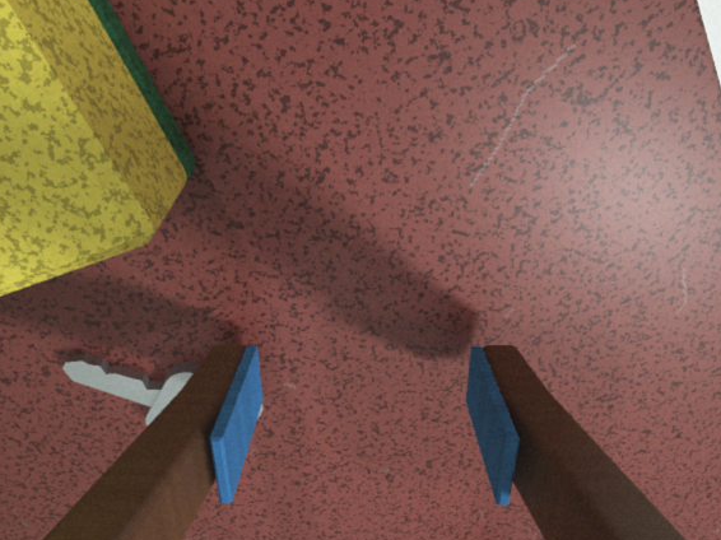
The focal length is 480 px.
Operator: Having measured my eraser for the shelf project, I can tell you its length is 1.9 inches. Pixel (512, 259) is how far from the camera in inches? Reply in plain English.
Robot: 4.1 inches or so.
